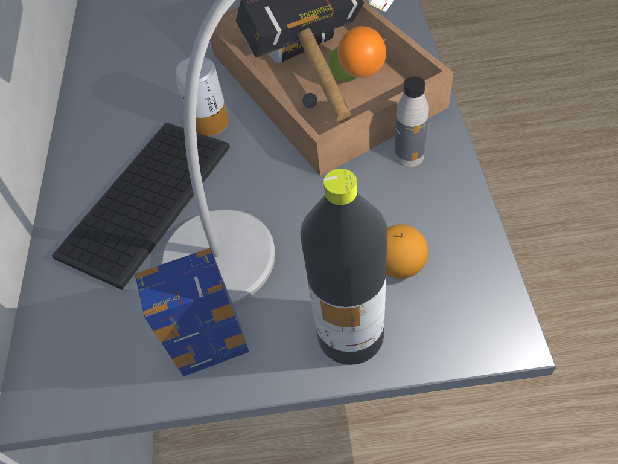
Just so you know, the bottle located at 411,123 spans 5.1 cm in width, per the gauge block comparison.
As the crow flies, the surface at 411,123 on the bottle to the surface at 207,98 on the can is 36.7 cm.
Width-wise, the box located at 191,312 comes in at 10.2 cm.
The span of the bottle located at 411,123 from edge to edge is 5.1 cm.
